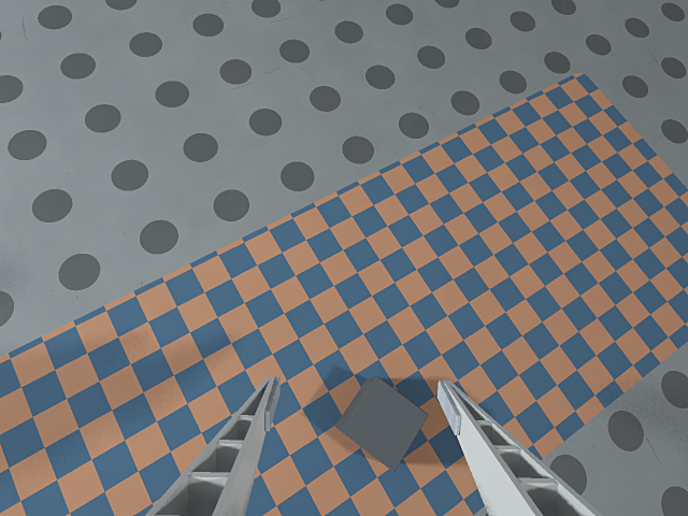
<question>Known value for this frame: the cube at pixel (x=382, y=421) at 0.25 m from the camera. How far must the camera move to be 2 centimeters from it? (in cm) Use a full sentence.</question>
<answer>That would be 23 centimeters.</answer>
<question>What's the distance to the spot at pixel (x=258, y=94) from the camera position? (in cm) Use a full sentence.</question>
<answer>The range from the camera to the spot at pixel (x=258, y=94) is 36.4 centimeters.</answer>
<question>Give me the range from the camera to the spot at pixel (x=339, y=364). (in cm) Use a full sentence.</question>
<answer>The range from the camera to the spot at pixel (x=339, y=364) is 29.7 centimeters.</answer>
